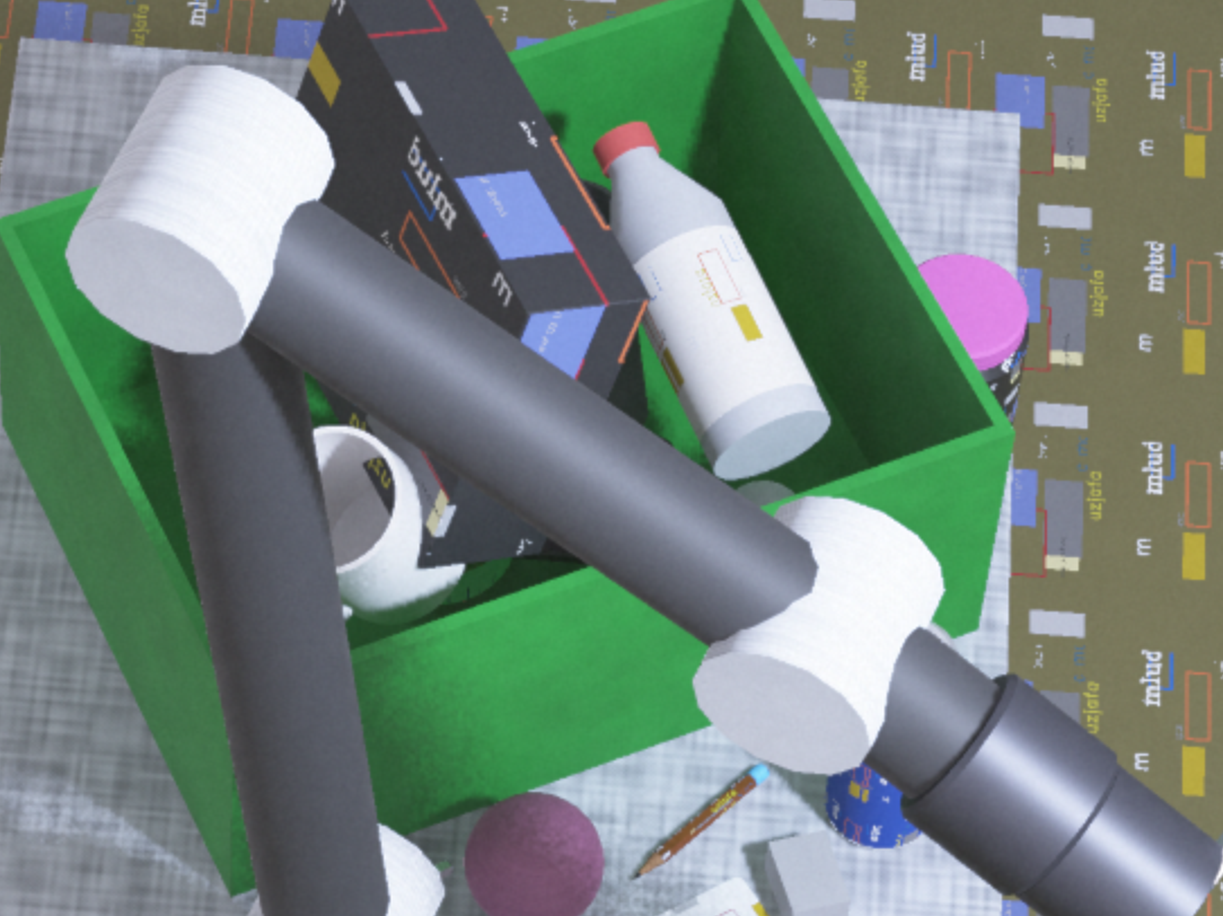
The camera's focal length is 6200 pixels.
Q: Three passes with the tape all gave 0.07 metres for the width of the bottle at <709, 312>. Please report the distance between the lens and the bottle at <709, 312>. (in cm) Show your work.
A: Actual size = 7.0 cm (your figure)
Edges: (643, 324), (754, 268)
Size in the image = √((754 - 643)² + (324 - 268)²) = 124 px
Distance from the camera = focal length · actual size / size in the image = 6200 · 7.0 / 124 = 350.0 cm
